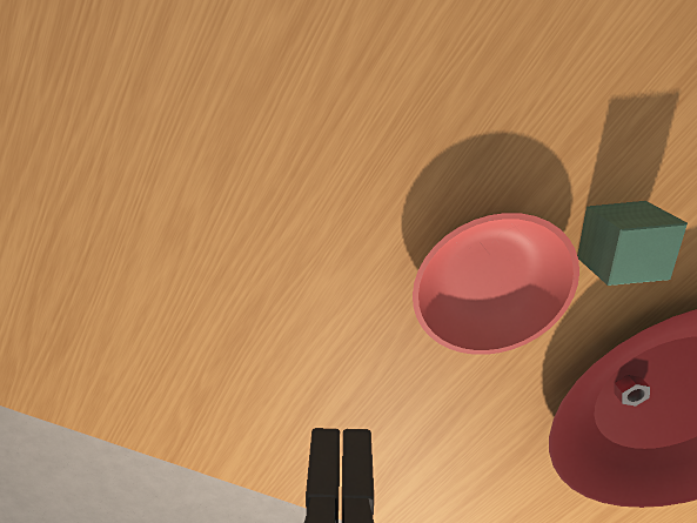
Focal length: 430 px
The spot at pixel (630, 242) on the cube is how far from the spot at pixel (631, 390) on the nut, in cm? 11.8 cm
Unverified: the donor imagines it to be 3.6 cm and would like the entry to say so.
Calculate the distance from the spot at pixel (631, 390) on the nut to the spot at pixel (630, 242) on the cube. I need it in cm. 11.8 cm
